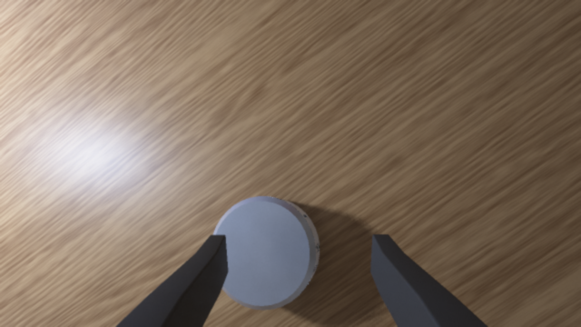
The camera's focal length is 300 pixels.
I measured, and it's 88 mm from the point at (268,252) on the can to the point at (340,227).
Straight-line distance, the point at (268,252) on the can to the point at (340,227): 88 mm.
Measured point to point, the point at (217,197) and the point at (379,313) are 225 mm apart.
